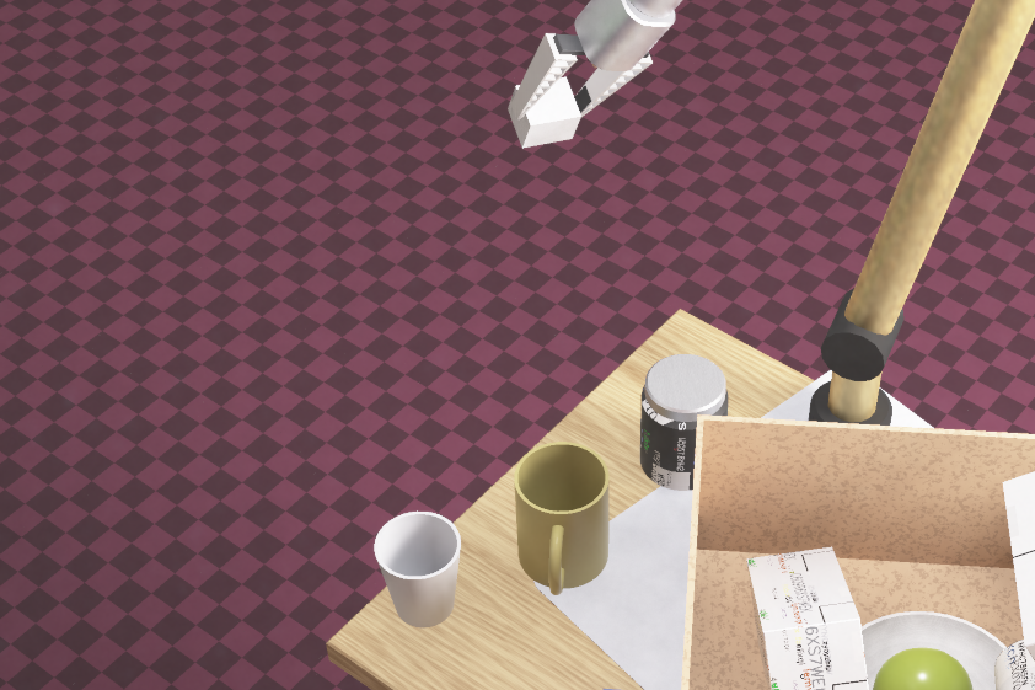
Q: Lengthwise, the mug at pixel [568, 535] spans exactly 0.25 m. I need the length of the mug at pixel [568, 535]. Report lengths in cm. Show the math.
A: Real span ≈ 25.0 cm (as stated)
No estimate is needed, so the answer is 25.0 cm.
